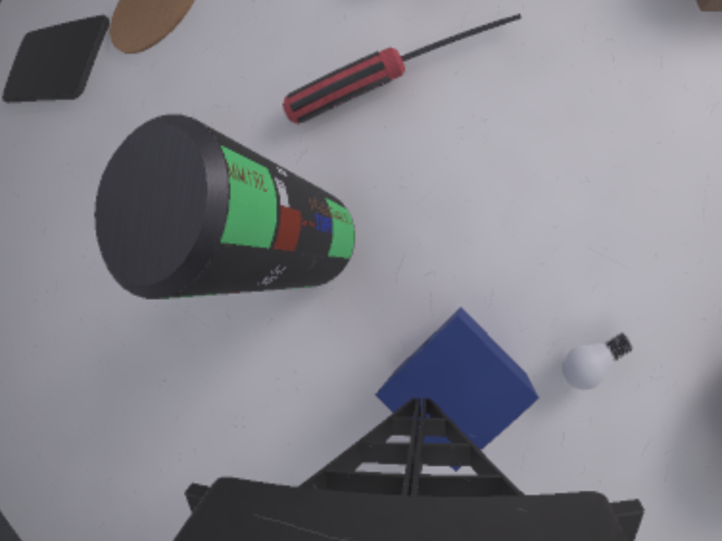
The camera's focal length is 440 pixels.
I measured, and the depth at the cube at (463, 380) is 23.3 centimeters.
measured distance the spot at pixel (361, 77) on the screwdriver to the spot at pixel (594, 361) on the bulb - 25.2 centimeters
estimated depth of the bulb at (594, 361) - 24.7 centimeters
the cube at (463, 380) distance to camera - 23.3 centimeters
